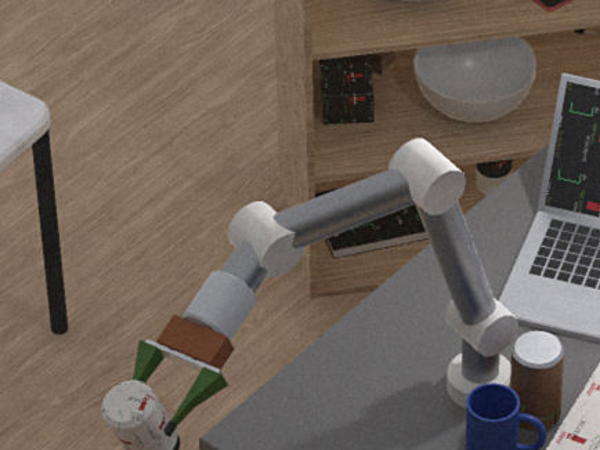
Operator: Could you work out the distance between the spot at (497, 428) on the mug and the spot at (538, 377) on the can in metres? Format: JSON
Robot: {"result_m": 0.09}
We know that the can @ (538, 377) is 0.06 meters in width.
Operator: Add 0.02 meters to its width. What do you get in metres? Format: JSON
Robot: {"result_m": 0.08}
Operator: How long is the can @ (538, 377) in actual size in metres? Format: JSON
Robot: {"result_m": 0.1}
